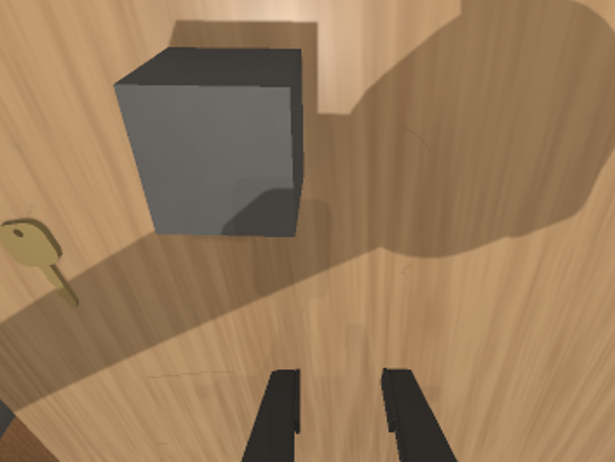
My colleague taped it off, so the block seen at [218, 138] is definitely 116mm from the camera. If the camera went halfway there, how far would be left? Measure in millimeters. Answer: Going by the figure you gave, it's 58mm.
